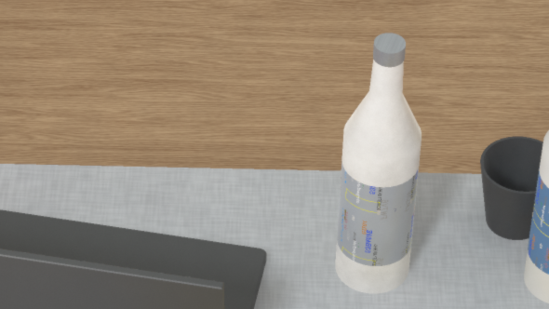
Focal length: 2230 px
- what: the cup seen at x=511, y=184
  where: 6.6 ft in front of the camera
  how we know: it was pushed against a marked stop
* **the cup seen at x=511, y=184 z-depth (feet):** 6.6
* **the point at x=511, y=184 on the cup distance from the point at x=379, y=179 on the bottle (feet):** 0.7
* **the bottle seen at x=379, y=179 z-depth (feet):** 6
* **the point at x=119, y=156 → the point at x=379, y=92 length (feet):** 3.5
